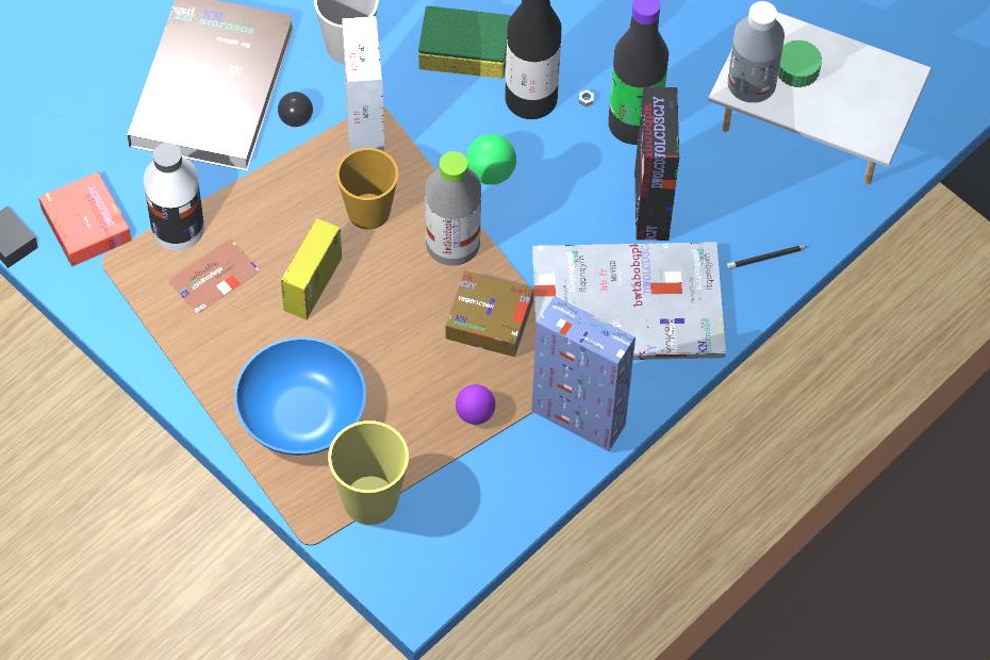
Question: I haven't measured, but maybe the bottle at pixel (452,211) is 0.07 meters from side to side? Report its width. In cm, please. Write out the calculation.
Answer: Depth ≈ 317.0 cm
Edge pixels: (426, 208), (480, 208)
Apparent span = 480 - 426 = 54 px
Focal length ≈ 2960 px
Real span = depth × apparent span / focal length = 317.0 × 54 / 2960 = 5.8 cm
